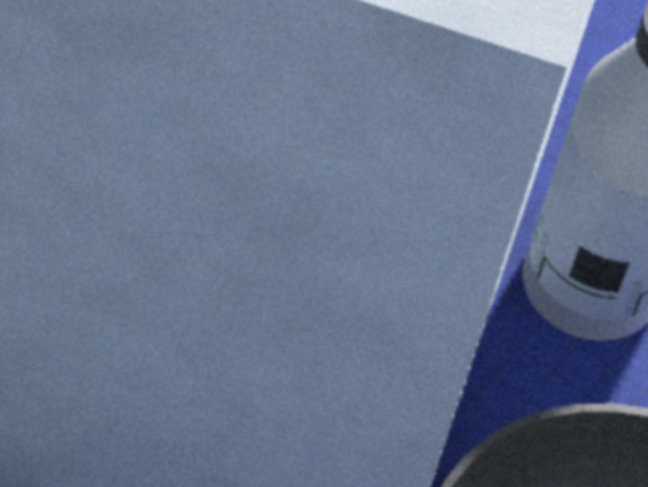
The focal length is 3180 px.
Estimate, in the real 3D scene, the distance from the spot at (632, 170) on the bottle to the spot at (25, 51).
10.7 inches
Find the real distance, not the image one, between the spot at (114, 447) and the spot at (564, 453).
6.5 inches
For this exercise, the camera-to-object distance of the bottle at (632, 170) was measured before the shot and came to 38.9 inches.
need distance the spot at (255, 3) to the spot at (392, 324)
5 inches
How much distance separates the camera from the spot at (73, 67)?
31.9 inches
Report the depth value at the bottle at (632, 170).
38.9 inches
